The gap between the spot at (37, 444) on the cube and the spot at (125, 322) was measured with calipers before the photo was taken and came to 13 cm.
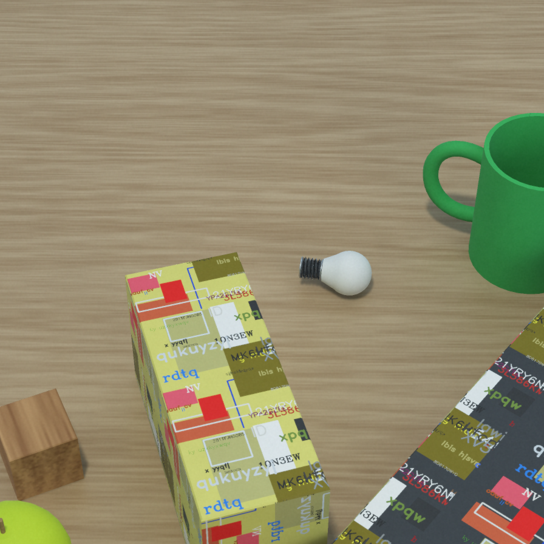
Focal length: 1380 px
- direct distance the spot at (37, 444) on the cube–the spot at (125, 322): 13 cm
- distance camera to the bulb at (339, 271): 83 cm
